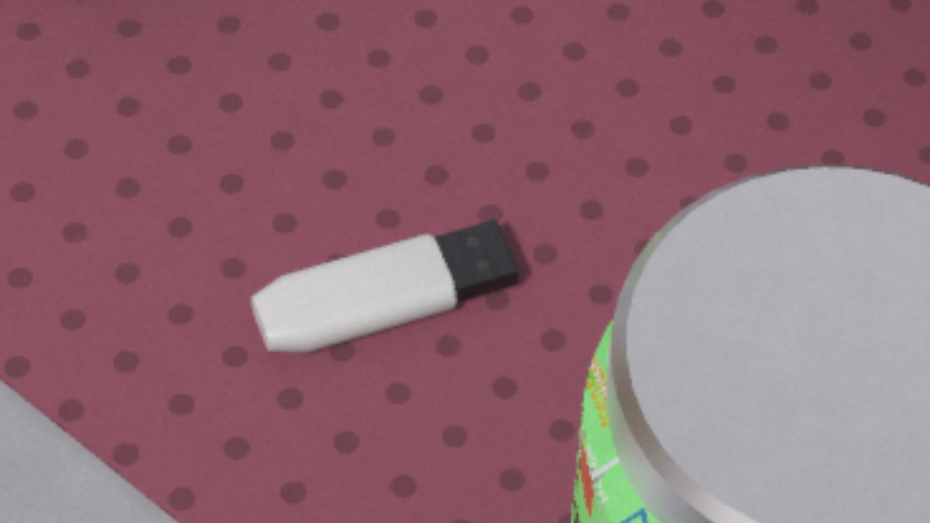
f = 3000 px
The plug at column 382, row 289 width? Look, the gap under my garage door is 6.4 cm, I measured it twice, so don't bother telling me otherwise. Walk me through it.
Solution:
Distance from the camera ~ 52.3 cm
Edge pixels: (373, 251), (395, 323)
Apparent size = sqrt((395 - 373)**2 + (323 - 251)**2) = 75 px
Real size = distance from the camera * apparent size / focal length = 52.3 * 75 / 3000 = 1.3 cm
